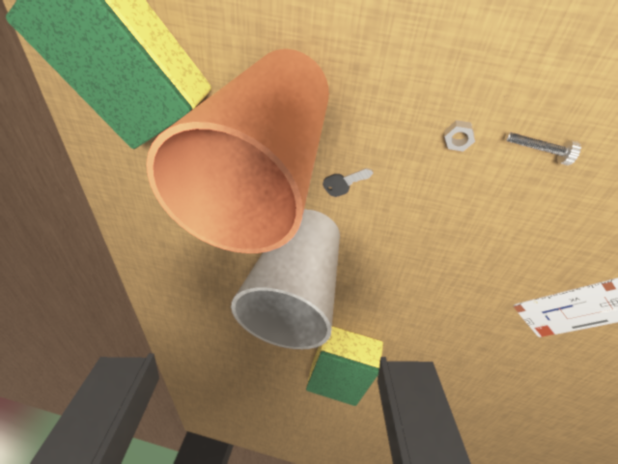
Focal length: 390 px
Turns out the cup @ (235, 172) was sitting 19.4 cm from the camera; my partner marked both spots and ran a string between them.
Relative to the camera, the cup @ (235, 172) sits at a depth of 19.4 cm.
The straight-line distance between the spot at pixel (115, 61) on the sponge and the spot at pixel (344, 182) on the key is 14 cm.
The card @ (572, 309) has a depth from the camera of 27.7 cm.
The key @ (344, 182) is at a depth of 24.6 cm.
